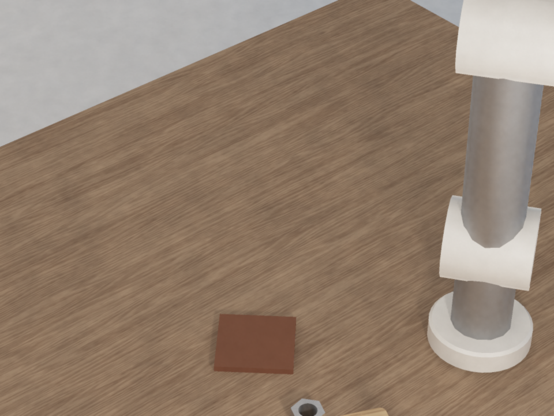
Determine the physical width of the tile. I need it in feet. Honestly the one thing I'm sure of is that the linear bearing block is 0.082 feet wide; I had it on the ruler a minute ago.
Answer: approx. 0.3 feet
